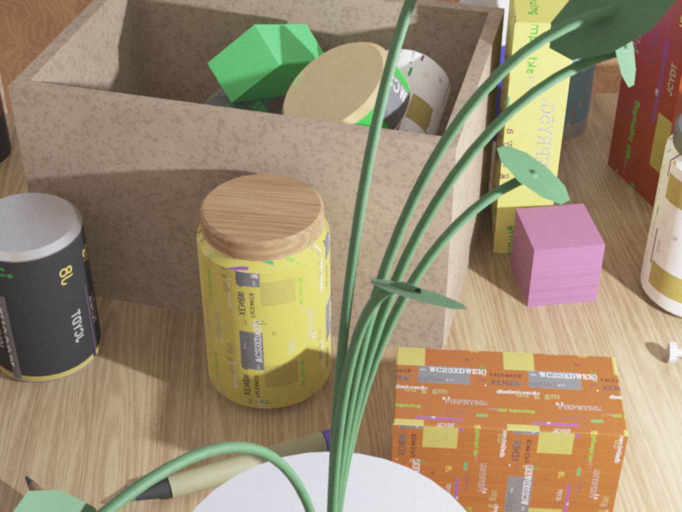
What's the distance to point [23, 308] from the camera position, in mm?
~760mm

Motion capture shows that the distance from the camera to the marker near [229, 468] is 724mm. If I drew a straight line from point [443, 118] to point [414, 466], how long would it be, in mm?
~343mm

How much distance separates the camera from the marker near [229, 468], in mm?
724mm

